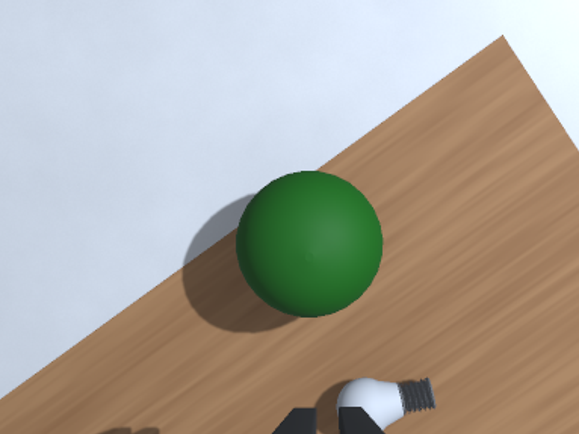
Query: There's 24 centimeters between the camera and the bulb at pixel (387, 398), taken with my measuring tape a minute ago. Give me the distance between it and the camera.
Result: Based on your figure, 24 centimeters.
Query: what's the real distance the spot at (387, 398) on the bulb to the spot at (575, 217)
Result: It comes to 10.2 centimeters.
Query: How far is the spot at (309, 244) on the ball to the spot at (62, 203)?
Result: It comes to 10.9 centimeters.
